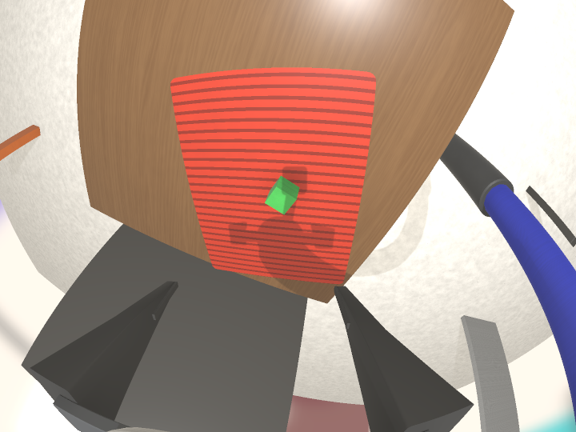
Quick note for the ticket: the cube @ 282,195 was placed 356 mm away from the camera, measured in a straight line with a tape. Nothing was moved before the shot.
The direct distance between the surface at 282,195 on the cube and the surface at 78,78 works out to 469 mm.
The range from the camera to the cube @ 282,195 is 356 mm.
